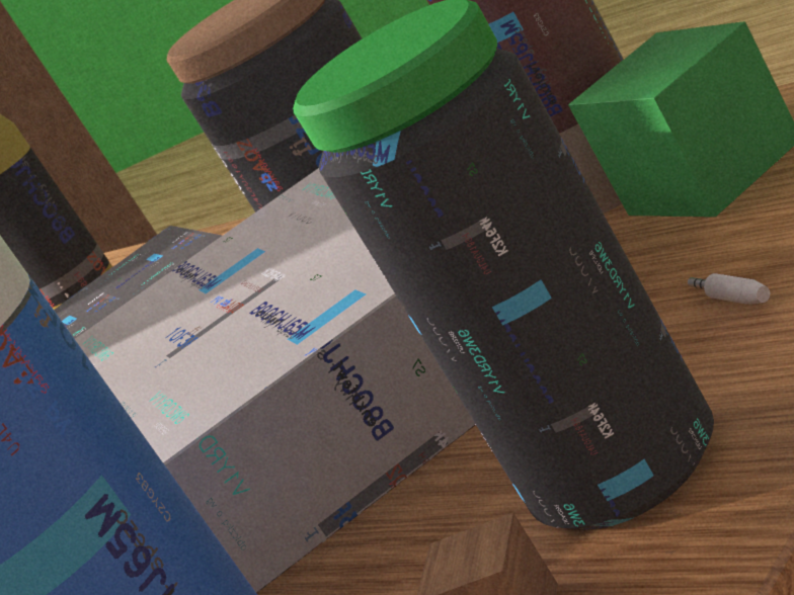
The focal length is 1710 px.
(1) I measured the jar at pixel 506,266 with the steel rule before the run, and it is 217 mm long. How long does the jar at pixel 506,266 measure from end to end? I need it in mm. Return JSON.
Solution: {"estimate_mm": 217}
